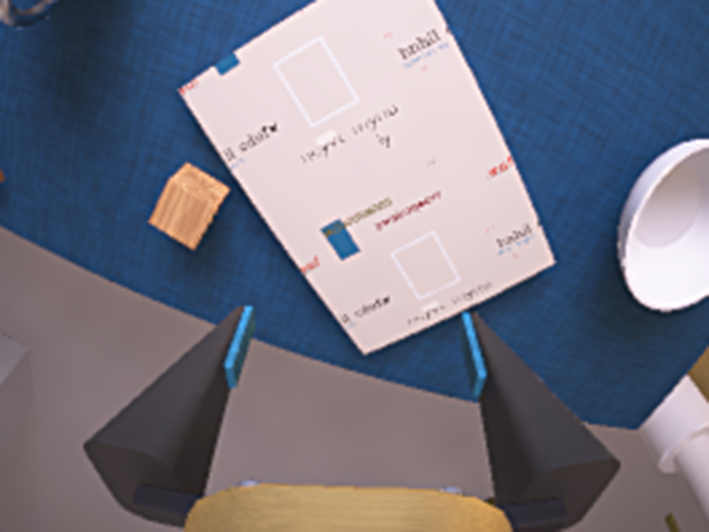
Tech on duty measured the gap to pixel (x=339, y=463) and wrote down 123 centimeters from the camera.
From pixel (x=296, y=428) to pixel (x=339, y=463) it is 19 centimeters.
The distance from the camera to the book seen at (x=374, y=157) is 18 centimeters.
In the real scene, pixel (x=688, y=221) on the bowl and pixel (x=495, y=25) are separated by 15 centimeters, point to point.
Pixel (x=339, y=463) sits 123 centimeters from the camera.
